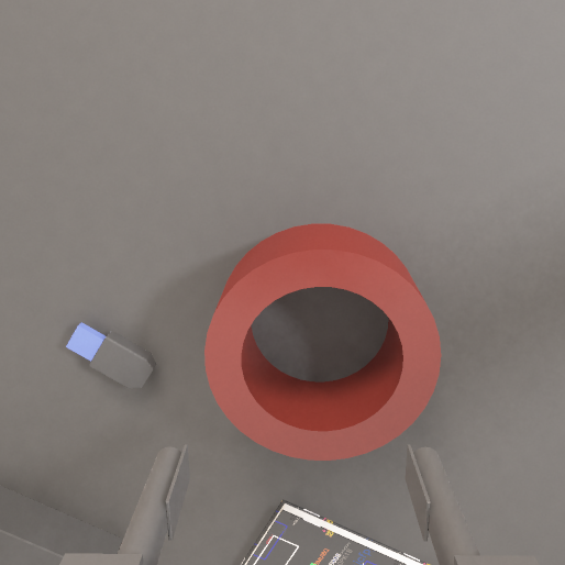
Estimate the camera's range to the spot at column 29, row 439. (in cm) 33.6 centimeters
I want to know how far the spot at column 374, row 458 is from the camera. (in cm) 33 centimeters
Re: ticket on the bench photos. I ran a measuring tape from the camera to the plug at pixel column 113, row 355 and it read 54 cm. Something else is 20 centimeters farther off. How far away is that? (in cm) 74 centimeters
